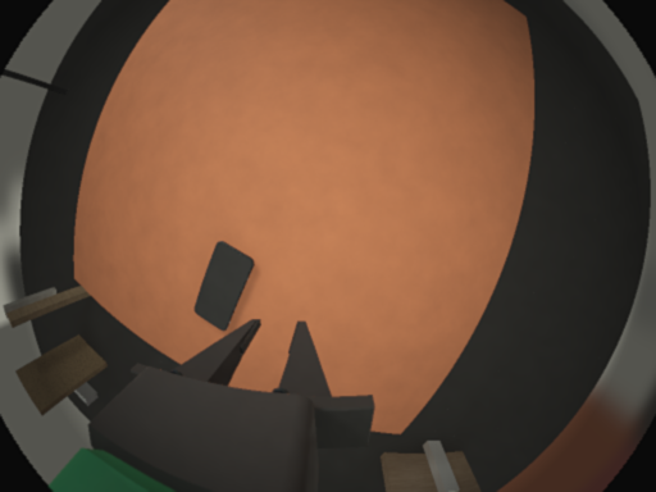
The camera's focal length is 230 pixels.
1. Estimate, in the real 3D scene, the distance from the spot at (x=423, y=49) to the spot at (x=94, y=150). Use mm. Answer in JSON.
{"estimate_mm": 767}
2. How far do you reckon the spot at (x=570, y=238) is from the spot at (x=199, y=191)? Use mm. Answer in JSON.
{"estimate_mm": 1960}
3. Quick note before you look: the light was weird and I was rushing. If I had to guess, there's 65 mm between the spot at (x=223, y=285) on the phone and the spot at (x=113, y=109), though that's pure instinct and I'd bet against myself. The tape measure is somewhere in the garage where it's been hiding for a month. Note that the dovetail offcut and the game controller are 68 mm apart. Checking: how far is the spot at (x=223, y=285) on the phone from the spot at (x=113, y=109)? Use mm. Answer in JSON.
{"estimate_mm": 528}
